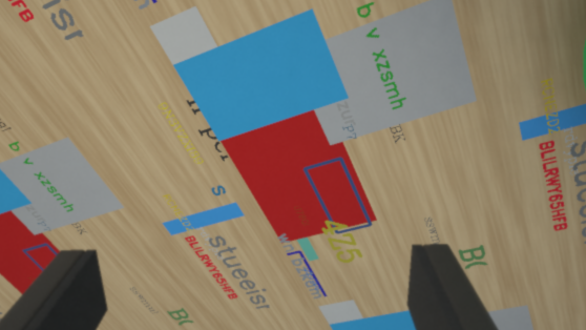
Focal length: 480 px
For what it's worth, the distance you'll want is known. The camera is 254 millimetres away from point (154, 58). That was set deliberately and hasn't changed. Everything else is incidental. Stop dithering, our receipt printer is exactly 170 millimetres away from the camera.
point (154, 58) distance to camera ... 254 millimetres
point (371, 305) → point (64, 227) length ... 226 millimetres
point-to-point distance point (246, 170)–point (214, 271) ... 97 millimetres
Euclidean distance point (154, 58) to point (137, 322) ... 239 millimetres
